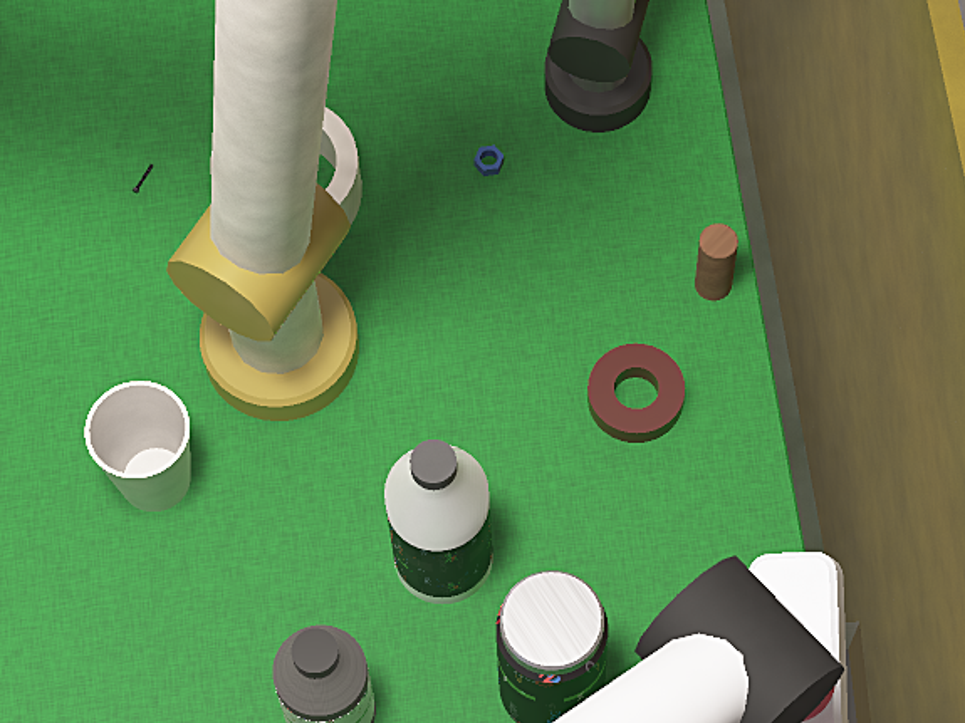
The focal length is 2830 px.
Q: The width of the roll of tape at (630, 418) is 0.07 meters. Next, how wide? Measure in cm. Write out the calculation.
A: Real size = 7.0 cm, as given
There's nothing to calculate: the width is 7.0 cm.
